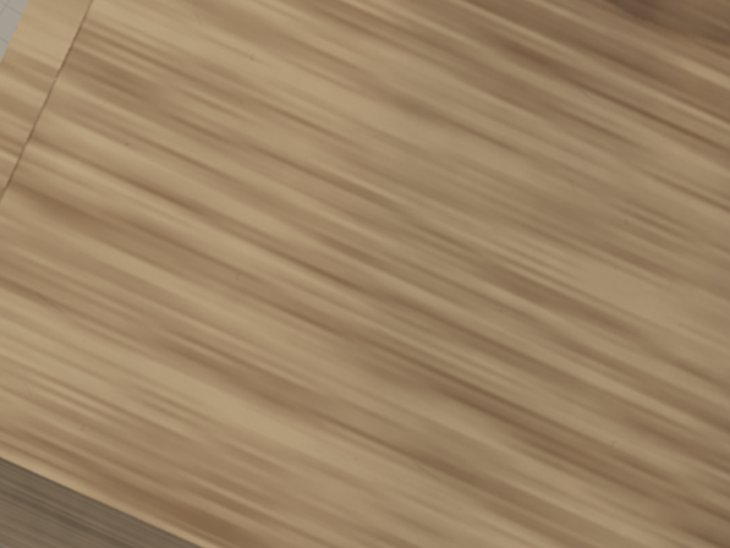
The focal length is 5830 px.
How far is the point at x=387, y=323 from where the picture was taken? 1.51m.
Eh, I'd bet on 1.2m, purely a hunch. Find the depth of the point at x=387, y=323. 1.51m.
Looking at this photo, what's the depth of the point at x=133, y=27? 1.52m.
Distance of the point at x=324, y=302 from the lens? 1.51m.
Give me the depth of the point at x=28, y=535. 1.78m.
